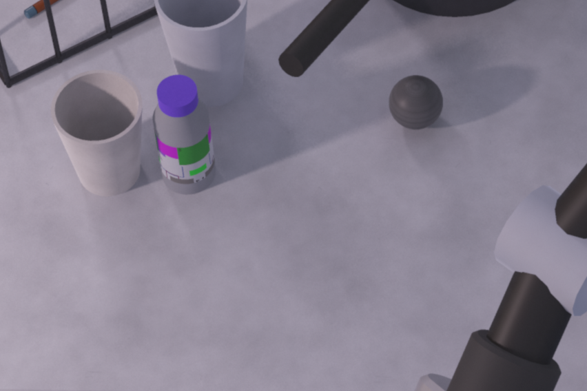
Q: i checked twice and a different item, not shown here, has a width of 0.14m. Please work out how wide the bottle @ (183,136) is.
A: 0.04m.
